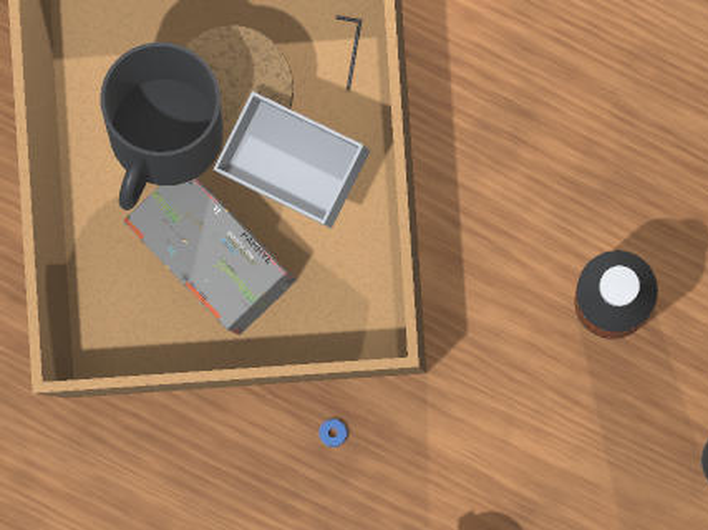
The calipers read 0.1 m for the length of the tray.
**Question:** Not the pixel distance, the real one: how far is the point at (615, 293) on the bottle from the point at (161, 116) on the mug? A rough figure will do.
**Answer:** 0.4 m

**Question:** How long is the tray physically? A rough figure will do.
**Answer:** According to the information above, 0.1 m.

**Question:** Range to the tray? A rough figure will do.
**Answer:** The camera is 1.6 m from the tray.

